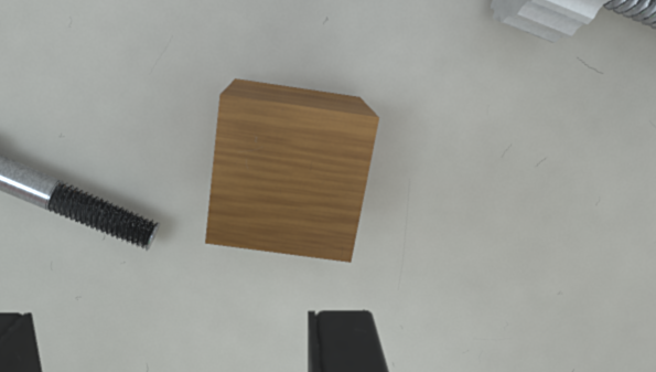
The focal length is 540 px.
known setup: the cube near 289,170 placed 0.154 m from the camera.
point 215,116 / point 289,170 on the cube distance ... 0.052 m
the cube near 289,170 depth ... 0.154 m
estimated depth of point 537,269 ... 0.218 m
